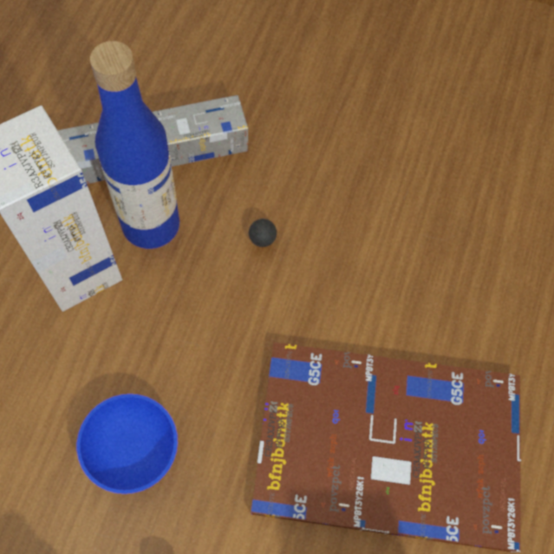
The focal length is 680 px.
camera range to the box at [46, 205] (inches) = 20
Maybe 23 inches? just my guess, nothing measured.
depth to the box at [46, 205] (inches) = 20
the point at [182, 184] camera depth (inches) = 28
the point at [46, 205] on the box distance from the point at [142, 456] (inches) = 9
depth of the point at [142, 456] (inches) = 23
